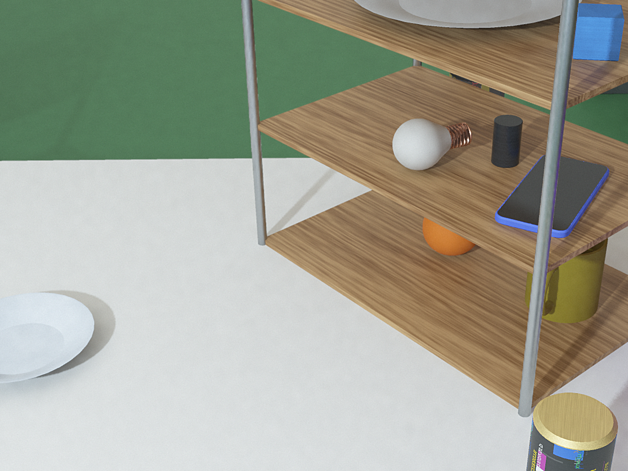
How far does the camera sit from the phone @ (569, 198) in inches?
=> 37.7 inches.
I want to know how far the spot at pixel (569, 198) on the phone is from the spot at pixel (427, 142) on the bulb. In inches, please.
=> I get 6 inches.
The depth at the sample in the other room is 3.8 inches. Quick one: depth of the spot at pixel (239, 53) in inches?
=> The spot at pixel (239, 53) sits about 165.3 inches away.
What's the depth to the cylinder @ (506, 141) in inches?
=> The camera is 40 inches from the cylinder @ (506, 141).
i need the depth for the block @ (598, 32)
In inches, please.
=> 33.3 inches.
